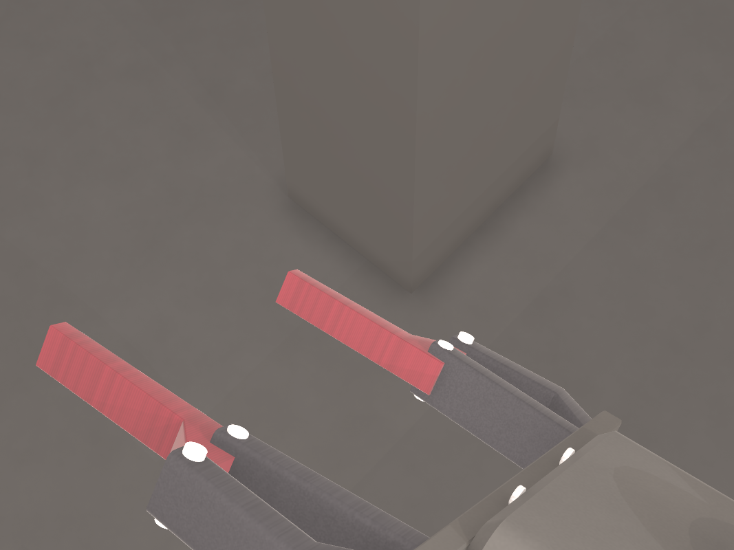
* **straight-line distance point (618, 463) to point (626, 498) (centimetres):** 1.8
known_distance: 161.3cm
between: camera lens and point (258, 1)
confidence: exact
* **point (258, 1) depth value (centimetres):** 161.3
